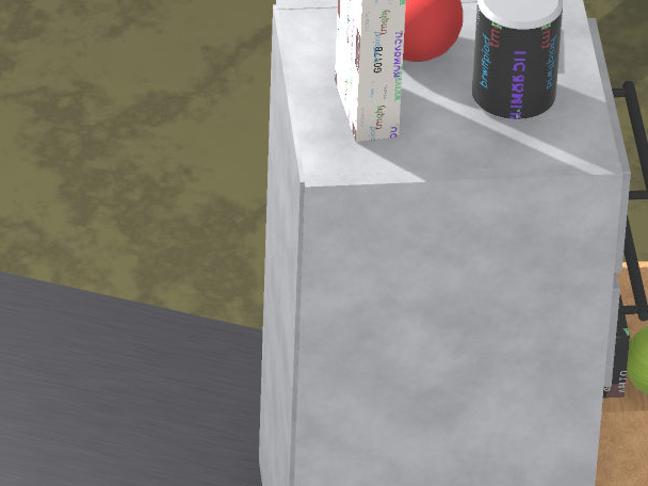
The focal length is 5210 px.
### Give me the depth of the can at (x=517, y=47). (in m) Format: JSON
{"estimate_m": 4.5}

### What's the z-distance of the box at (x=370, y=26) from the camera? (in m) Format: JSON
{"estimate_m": 4.45}

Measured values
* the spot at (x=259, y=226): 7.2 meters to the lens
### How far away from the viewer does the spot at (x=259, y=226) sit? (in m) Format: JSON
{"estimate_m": 7.2}

